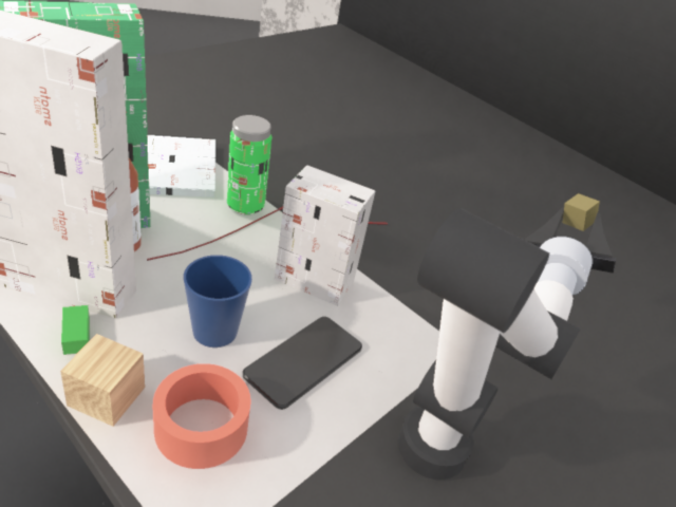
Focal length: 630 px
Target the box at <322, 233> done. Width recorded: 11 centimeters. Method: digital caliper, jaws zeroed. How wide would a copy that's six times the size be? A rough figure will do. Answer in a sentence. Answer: That comes to 66 centimeters.
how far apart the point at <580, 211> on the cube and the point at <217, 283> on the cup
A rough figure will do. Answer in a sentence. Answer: Measured in 3D, the distance from the point at <580, 211> on the cube to the point at <217, 283> on the cup is 48 centimeters.
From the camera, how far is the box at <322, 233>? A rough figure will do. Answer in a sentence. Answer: The distance from the camera to the box at <322, 233> is 81 centimeters.
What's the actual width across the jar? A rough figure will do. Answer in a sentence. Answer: The physical width of the jar comes out to 6 centimeters.
